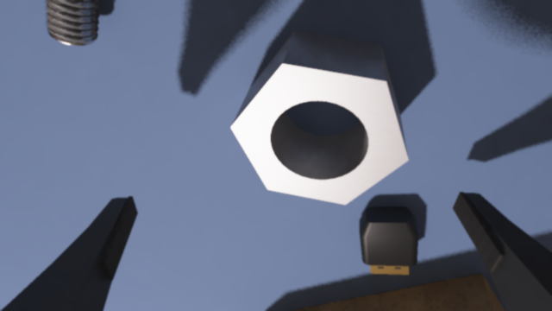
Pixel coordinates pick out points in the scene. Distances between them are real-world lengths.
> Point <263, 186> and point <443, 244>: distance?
2.8 in.
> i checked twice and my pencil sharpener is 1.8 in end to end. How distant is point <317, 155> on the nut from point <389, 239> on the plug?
1.7 in.
